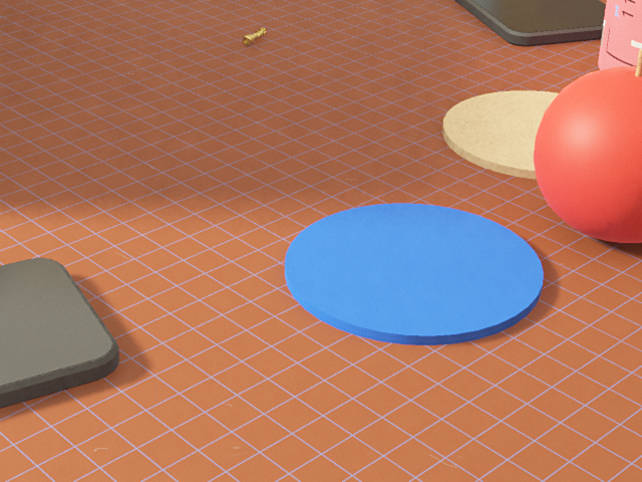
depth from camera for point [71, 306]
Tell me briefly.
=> The camera is 41.4 cm from point [71, 306].
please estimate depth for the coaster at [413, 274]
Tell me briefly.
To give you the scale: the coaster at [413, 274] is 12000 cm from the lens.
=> 12000 cm can't be right. It looks like about 44.5 cm.
